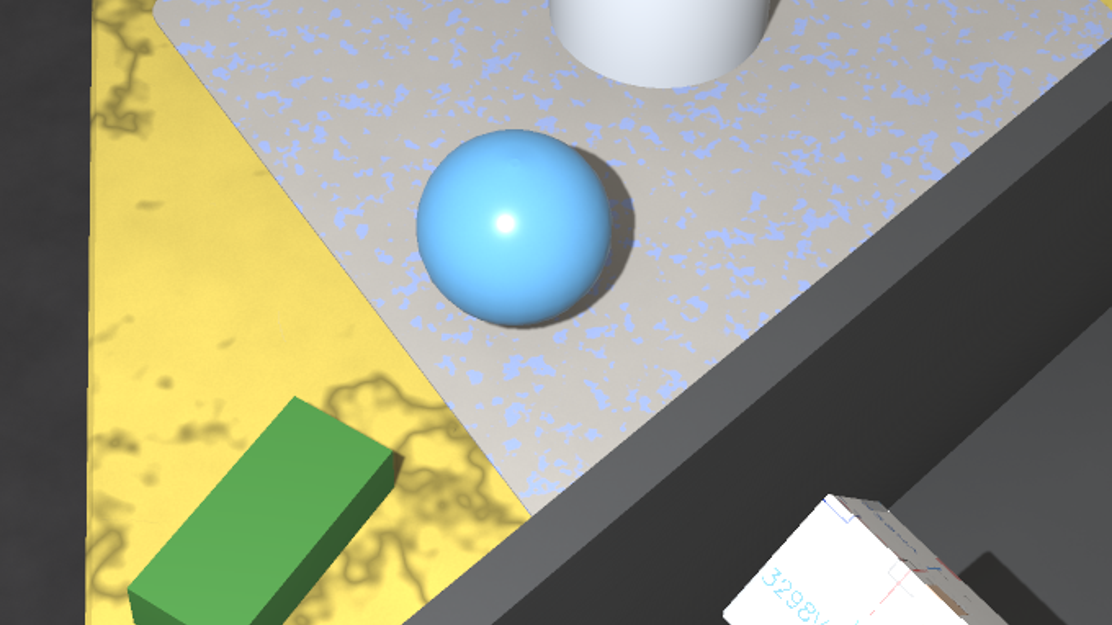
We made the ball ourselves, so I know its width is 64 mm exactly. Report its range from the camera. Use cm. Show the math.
Physical size = 6.4 cm (from the question)
Edge pixels: (417, 227), (610, 227)
Apparent size = 610 - 417 = 193 px
Focal length ≈ 2530 px
Distance from the camera = focal length × physical size / apparent size = 2530 × 6.4 / 193 = 83.9 cm
